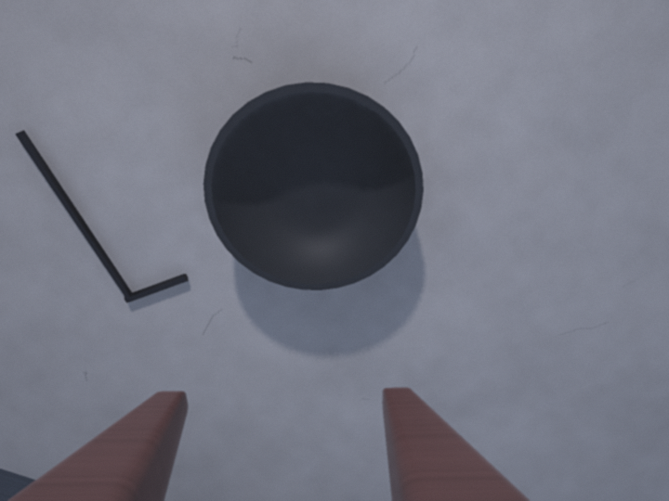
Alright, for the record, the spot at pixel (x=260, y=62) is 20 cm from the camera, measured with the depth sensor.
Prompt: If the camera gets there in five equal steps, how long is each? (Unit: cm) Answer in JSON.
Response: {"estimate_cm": 4}

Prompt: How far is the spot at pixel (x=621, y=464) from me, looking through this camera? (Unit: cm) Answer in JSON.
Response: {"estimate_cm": 31}

